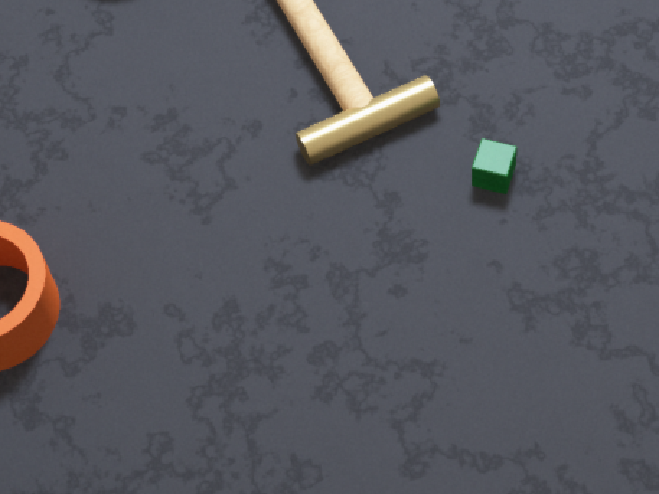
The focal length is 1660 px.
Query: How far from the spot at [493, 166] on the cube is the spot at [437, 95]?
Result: Approximately 79 mm.
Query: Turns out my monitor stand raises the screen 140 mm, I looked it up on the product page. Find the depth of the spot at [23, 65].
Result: Approximately 1328 mm.
